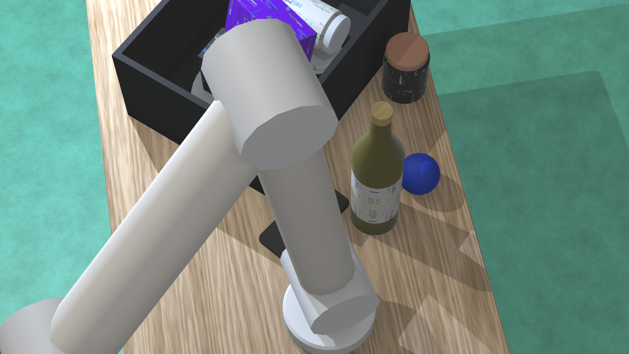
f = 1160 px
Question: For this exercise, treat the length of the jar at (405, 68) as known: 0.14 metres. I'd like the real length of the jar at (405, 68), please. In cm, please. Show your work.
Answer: True span = 14.0 cm (your figure)
There's nothing to calculate: the length is 14.0 cm.
